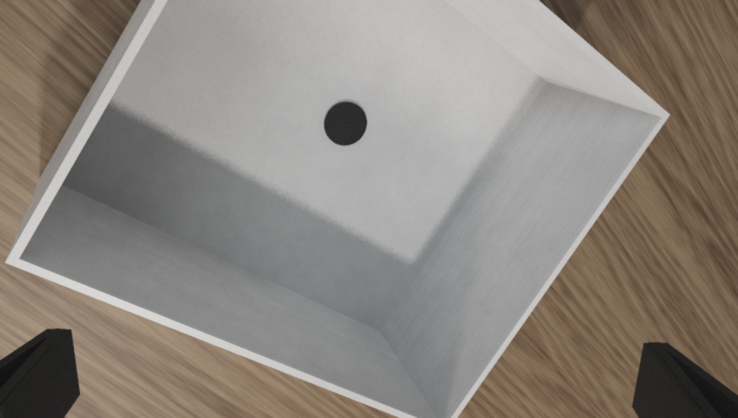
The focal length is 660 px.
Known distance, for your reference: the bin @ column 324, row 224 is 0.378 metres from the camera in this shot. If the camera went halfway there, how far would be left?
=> 0.189 metres
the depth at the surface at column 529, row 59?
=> ~0.365 metres
